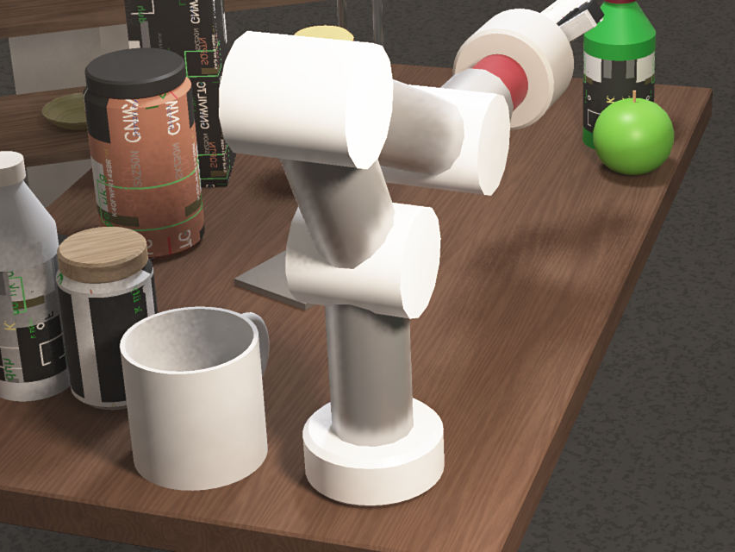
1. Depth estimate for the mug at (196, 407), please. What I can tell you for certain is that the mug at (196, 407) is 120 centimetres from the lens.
120 centimetres.
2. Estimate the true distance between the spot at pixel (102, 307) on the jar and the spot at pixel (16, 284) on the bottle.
Straight line: 6.7 centimetres.
